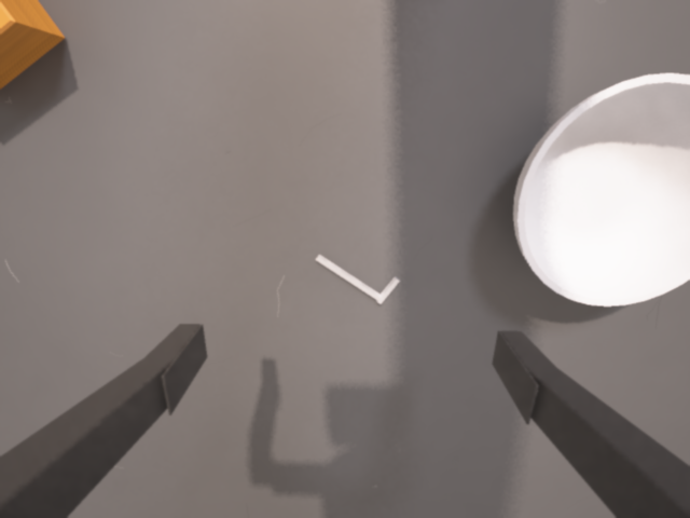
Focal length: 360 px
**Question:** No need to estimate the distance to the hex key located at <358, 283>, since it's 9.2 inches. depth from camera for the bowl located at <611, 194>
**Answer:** 8.4 inches.

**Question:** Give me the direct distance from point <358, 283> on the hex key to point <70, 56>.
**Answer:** 8 inches.

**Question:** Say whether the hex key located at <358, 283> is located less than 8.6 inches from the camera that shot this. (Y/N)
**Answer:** N.

